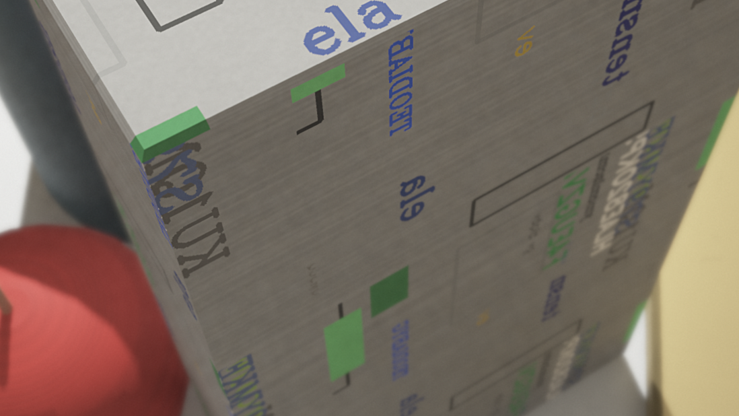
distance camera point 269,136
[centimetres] 11.6 cm.
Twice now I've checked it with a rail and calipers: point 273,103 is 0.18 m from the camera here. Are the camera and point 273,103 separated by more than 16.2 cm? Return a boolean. True
